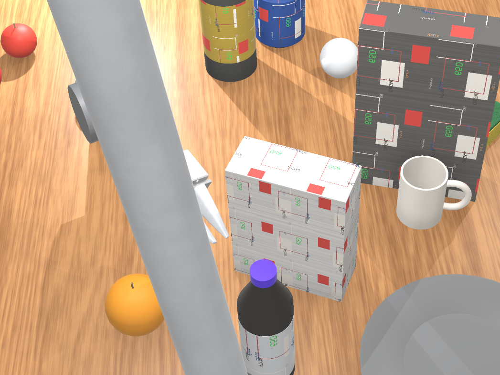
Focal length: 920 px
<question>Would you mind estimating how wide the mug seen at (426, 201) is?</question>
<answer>About 0.09 m</answer>
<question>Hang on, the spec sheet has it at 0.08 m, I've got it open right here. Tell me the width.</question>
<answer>0.08 m</answer>
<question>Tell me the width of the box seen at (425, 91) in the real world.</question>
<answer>About 0.17 m</answer>
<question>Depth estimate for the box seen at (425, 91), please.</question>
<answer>About 1.11 m</answer>
